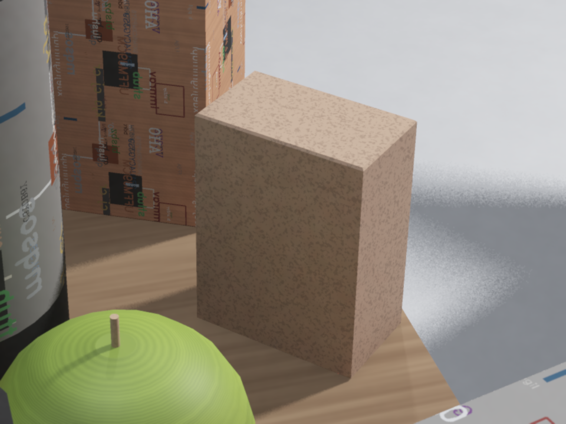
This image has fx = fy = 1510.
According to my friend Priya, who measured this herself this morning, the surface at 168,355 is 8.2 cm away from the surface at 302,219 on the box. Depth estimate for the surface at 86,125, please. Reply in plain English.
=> The camera is 50.2 cm from the surface at 86,125.
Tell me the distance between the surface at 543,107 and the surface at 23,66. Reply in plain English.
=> Straight line: 137.1 cm.
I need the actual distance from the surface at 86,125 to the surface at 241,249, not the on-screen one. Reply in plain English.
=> It comes to 8.5 cm.
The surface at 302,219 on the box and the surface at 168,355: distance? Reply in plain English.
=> I'll go with the given 8.2 cm.
